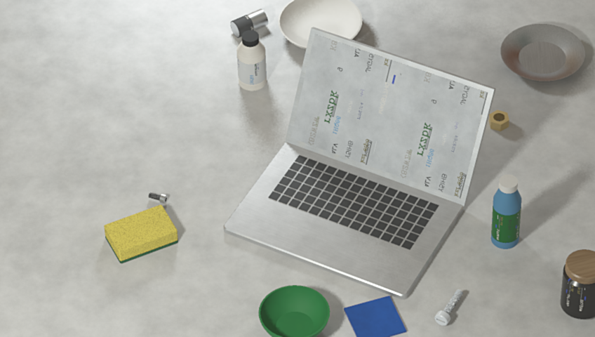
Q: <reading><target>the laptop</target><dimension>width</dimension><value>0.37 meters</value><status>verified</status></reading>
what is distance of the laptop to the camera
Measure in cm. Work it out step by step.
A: True size = 37.0 cm (as stated)
Edge pixels: (287, 133), (465, 200)
Size in pixels = sqrt((465 - 287)^2 + (200 - 133)^2) = 190 px
Focal length ≈ 2230 px
Distance = focal length * true size / size in pixels = 2230 * 37.0 / 190 = 434.3 cm
